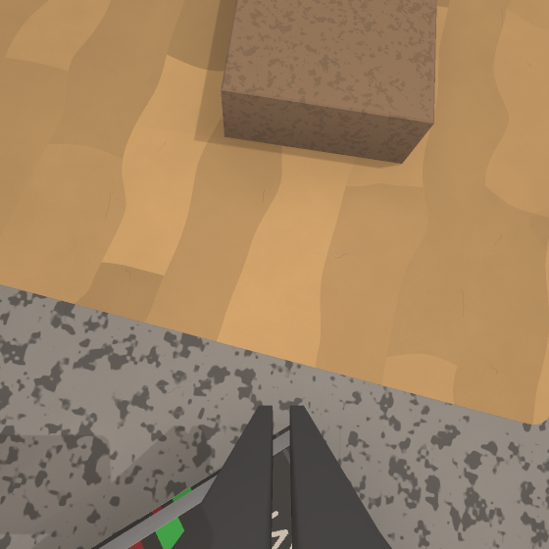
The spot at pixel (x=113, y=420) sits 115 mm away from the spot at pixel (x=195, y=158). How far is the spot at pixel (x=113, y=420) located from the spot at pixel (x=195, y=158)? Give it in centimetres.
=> 11.5 cm.
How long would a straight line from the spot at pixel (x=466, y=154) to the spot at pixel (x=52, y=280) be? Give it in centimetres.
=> 19.6 cm.
